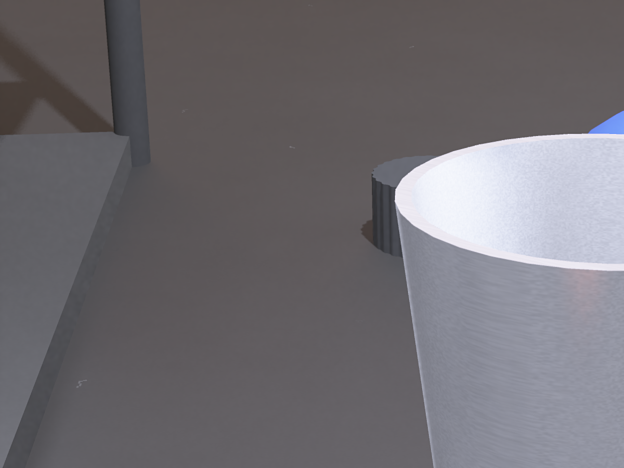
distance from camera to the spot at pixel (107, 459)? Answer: roughly 39 centimetres
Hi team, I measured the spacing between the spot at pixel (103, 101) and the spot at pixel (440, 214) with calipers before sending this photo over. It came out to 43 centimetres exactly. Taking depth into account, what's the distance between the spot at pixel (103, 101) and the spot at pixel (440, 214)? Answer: 43 centimetres
